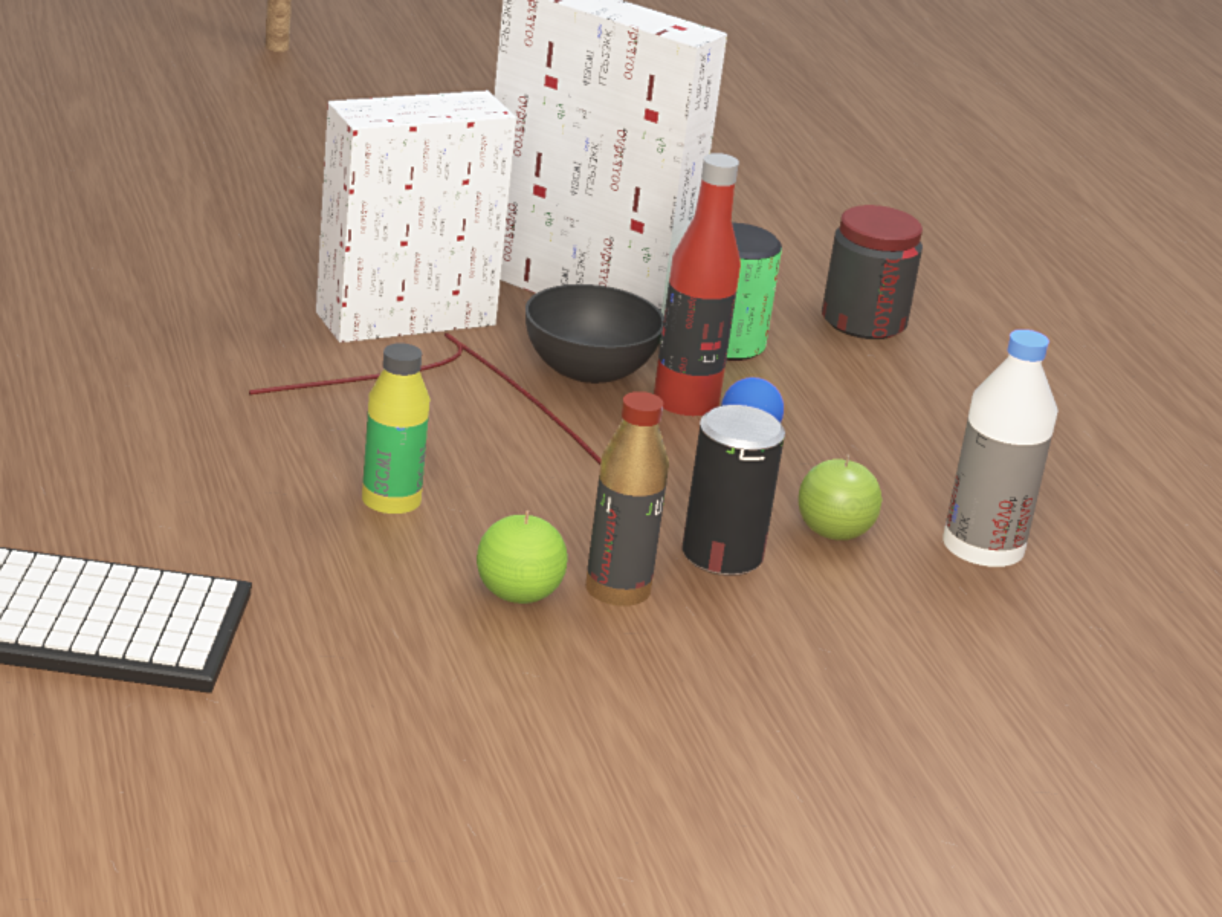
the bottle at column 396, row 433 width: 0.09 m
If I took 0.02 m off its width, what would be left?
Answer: 0.07 m
